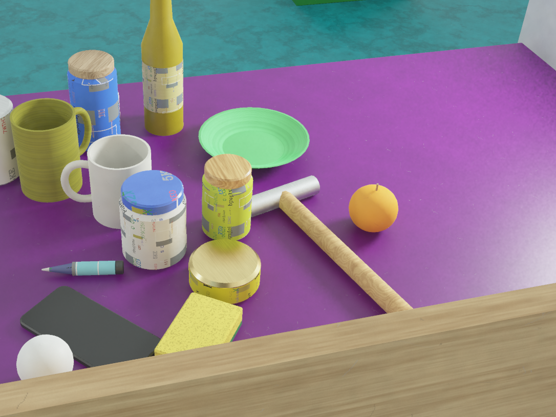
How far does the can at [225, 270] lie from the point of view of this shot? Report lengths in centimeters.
91.1
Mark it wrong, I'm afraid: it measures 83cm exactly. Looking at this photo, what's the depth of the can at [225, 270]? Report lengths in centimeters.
83
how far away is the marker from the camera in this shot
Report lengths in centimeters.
85.5
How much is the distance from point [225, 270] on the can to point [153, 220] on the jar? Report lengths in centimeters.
9.2
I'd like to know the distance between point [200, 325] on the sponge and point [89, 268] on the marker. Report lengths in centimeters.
15.4
